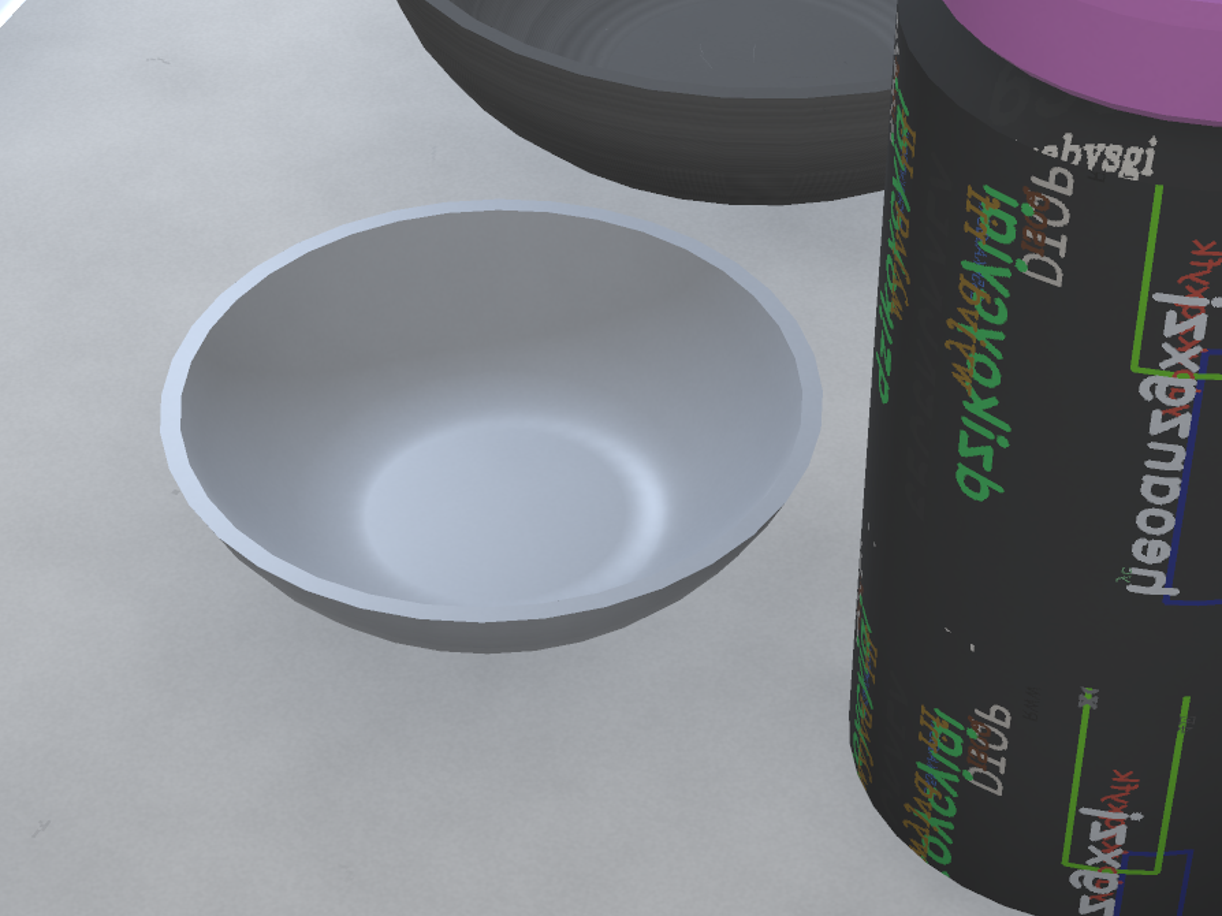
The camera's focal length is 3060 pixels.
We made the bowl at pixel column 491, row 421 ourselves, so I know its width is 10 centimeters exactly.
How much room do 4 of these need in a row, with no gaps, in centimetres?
40 centimeters.
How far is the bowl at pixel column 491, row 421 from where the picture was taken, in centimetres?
50 centimeters.
